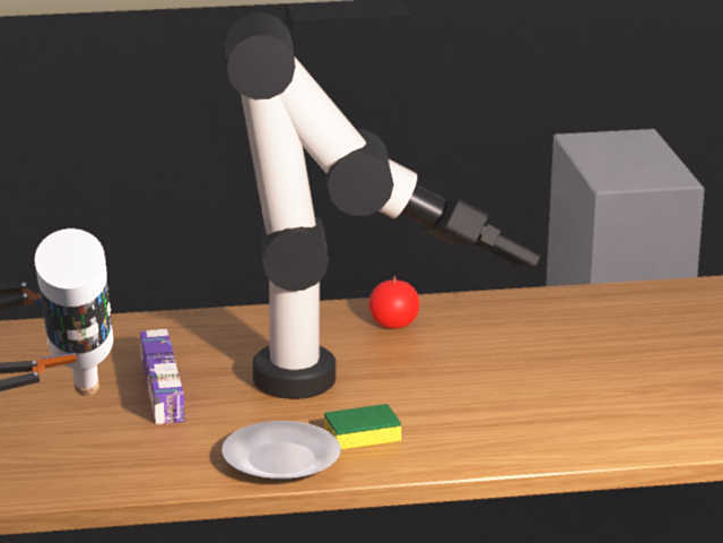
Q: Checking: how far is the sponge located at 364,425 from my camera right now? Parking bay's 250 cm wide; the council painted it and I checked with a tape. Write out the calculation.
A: True size ≈ 9.3 cm
Edge pixels: (328, 431), (399, 421)
Size in pixels = √((399 − 328)² + (431 − 421)²) = 72 px
Focal length ≈ 2190 px
Distance = focal length × true size / size in pixels = 2190 × 9.3 / 72 = 282.9 cm
